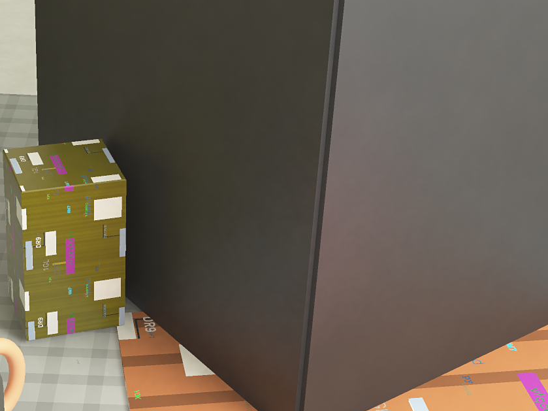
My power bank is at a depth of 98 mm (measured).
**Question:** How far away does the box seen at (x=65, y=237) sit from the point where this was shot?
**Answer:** 831 mm

